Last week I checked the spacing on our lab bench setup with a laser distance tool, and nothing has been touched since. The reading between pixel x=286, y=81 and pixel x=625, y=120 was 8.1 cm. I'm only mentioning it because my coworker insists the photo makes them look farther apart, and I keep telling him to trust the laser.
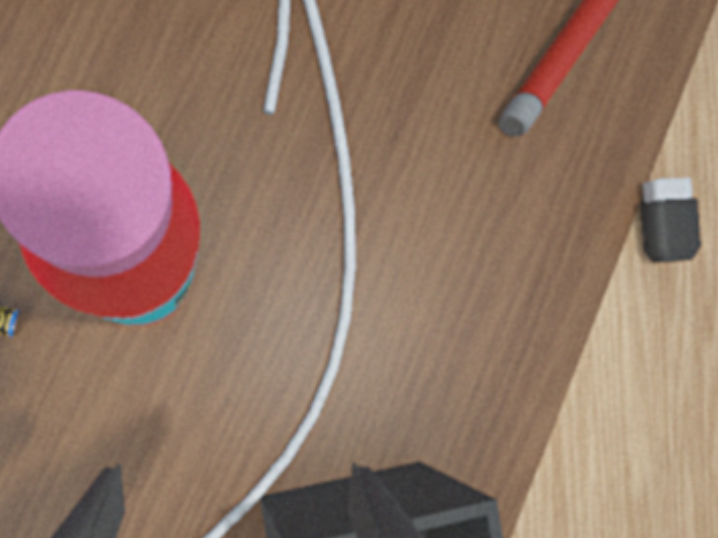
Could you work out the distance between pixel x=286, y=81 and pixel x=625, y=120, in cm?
From what you told me, 8.1 cm.
